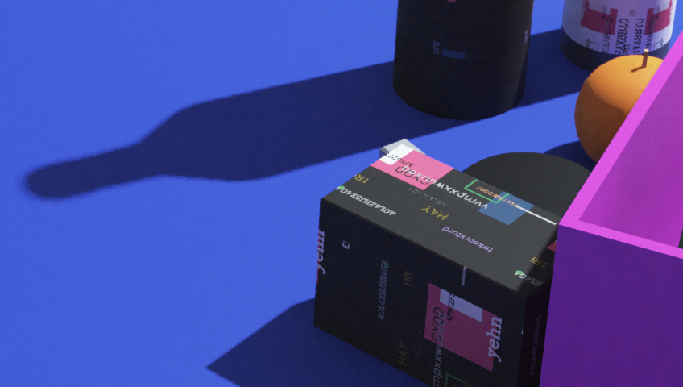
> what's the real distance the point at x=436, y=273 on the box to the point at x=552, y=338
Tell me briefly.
From the point at x=436, y=273 on the box to the point at x=552, y=338 it is 12.4 centimeters.
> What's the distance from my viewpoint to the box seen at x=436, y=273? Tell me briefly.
The distance from the camera to the box seen at x=436, y=273 is 115 centimeters.
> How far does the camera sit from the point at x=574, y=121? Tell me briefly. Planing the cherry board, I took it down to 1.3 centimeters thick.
Measured from the camera, the point at x=574, y=121 is 133.9 centimeters away.
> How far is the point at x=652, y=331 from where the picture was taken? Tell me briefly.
Along the camera's viewing axis, the point at x=652, y=331 is 101.4 centimeters out.
